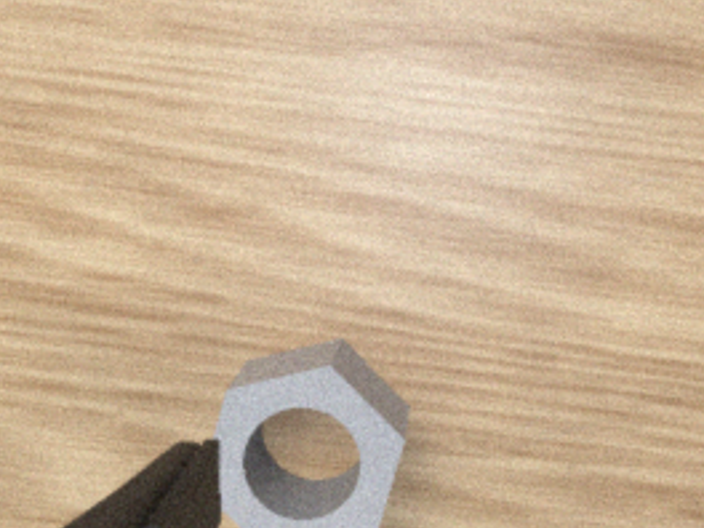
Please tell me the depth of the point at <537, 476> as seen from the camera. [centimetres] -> 24 centimetres
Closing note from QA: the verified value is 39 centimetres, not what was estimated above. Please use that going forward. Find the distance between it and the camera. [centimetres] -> 39 centimetres
